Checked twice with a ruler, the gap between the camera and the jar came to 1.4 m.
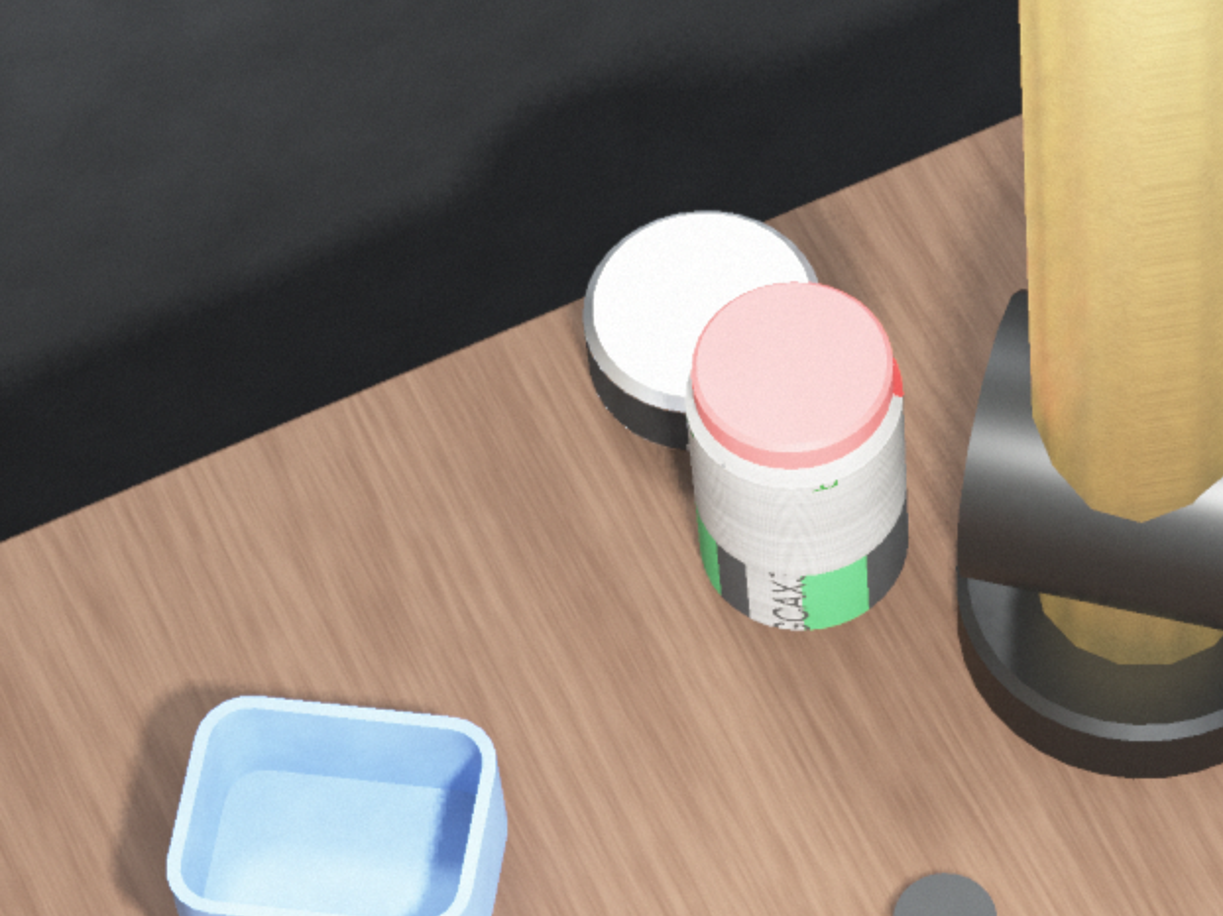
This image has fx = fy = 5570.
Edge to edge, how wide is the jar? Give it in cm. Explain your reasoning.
Distance ~ 140.0 cm (your figure)
Opposite edges: (693, 465), (902, 446)
Span in pixels = sqrt((902 - 693)**2 + (465 - 446)**2) = 210 px
Actual span = distance * span in pixels / focal length = 140.0 * 210 / 5570 = 5.3 cm
